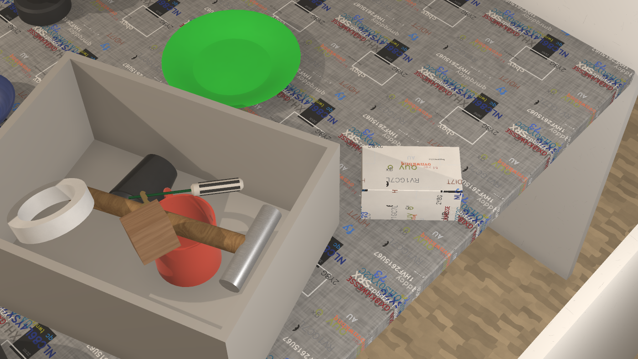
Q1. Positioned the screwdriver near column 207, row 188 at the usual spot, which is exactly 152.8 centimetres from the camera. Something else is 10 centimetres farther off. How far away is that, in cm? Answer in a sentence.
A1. It works out to 162.8 centimetres.

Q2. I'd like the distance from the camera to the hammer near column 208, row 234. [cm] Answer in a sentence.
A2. The distance from the camera to the hammer near column 208, row 234 is 143 centimetres.

